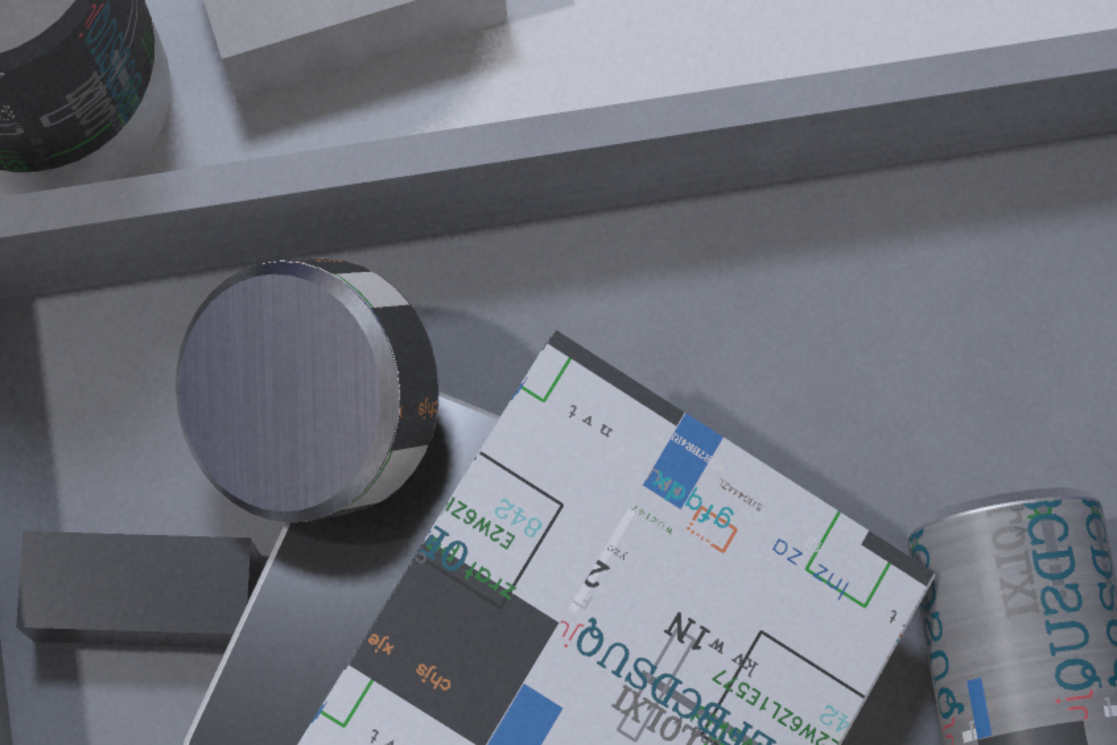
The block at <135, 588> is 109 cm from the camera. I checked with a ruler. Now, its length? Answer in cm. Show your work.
Depth ≈ 109.0 cm, as given
Edges: (18, 586), (251, 593)
Span in the image = sqrt((251 - 18)^2 + (593 - 586)^2) = 233 px
Focal length ≈ 3100 px
Real span = depth * span in the image / focal length = 109.0 * 233 / 3100 = 8.2 cm
